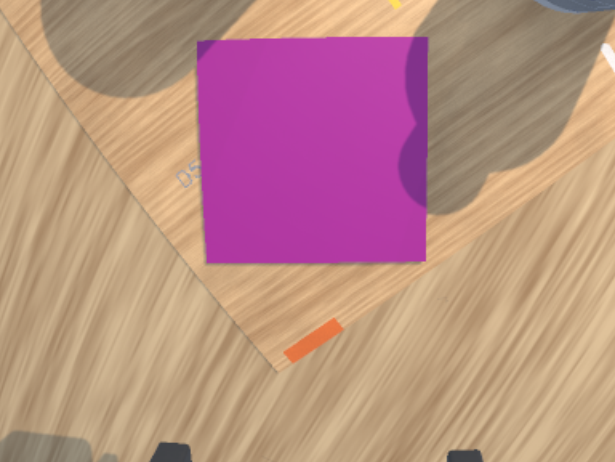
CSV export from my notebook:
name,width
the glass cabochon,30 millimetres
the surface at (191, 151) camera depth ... 300 millimetres.
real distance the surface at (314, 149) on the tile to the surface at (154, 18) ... 91 millimetres.
